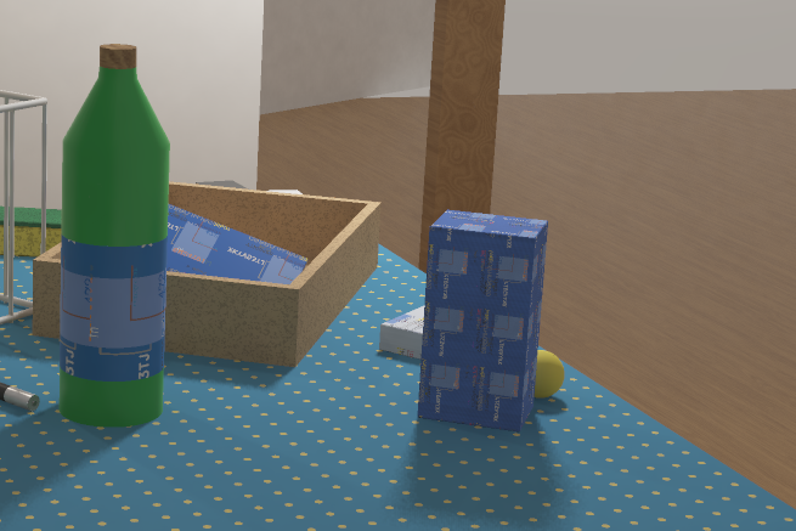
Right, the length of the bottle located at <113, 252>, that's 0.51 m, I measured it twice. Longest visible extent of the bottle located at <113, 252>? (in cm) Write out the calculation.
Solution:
Physical size = 51.0 cm (as stated)
No estimate is needed, so the answer is 51.0 cm.
